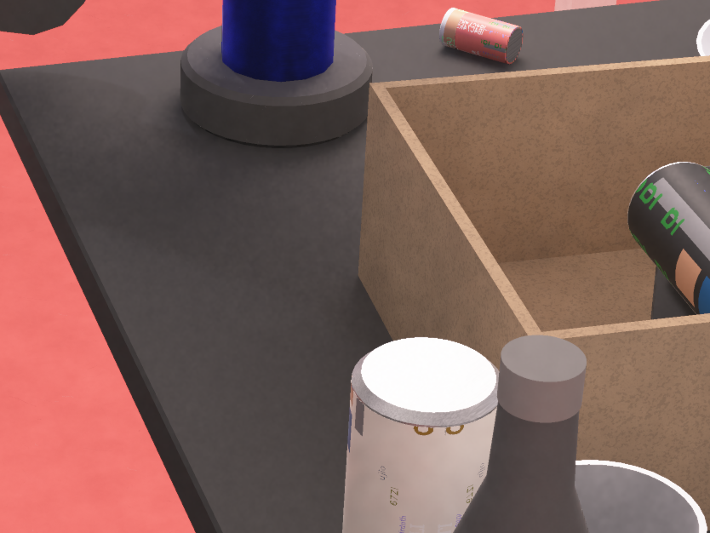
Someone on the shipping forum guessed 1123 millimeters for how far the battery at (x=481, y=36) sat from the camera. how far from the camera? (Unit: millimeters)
around 1538 millimeters
